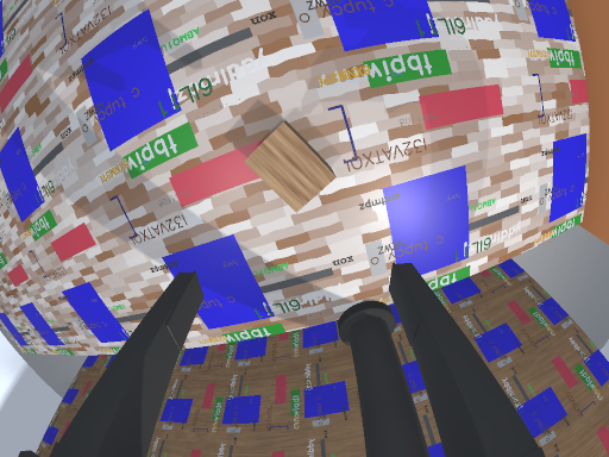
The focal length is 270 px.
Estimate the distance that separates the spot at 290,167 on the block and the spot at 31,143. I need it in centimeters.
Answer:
43.3
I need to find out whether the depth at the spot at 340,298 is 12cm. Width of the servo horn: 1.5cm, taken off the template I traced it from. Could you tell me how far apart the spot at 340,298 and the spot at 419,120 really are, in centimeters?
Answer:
25.9
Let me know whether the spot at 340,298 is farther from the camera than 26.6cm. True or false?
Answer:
true
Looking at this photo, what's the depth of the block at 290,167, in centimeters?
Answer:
24.4
